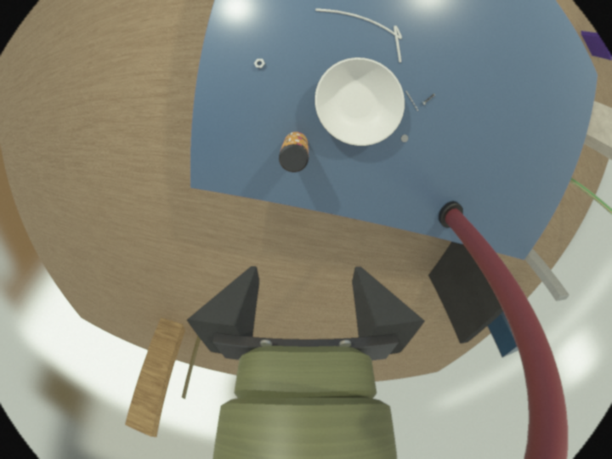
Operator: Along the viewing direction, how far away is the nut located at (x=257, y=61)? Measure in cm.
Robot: Depth: 35.4 centimeters.
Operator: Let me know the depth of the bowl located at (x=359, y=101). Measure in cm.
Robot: Maybe 41.3 centimeters.
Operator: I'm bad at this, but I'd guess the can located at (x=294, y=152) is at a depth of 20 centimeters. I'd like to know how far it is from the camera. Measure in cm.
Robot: That's 35.7 centimeters.
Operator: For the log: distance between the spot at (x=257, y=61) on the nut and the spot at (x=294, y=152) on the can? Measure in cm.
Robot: My estimate is 23.3 centimeters.
